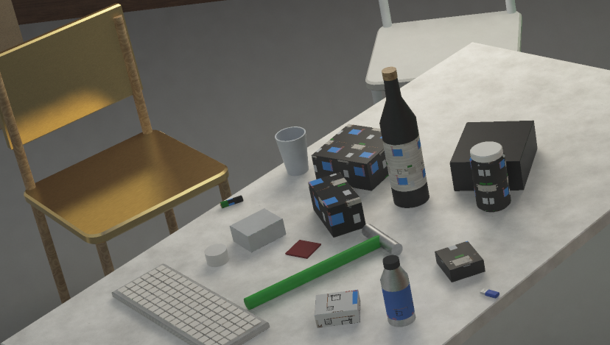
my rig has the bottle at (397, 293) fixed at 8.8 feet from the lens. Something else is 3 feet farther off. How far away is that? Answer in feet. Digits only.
11.8

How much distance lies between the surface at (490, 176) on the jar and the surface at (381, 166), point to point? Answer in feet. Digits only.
1

